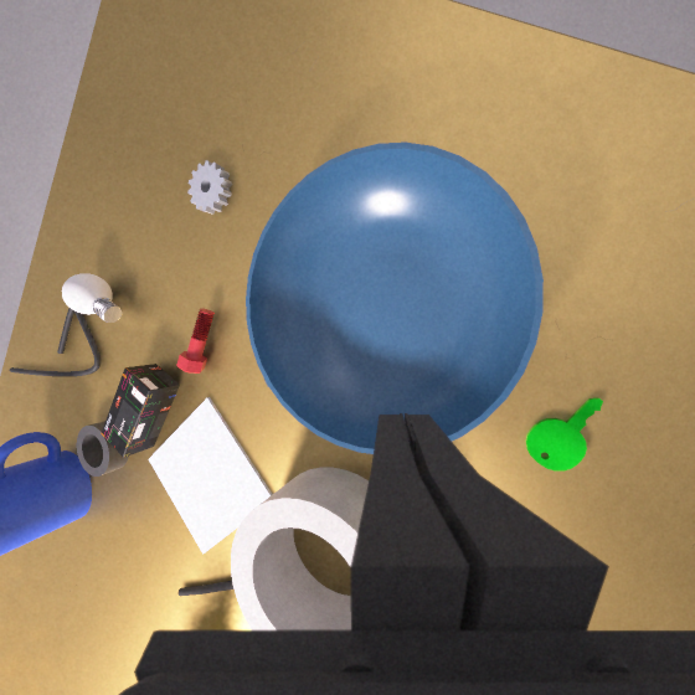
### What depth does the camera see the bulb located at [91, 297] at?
29.9cm.

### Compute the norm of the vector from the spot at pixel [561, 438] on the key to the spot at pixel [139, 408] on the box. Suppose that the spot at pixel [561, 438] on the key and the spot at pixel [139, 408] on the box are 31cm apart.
31cm.

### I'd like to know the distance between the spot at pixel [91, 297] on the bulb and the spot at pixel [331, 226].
23.8cm.

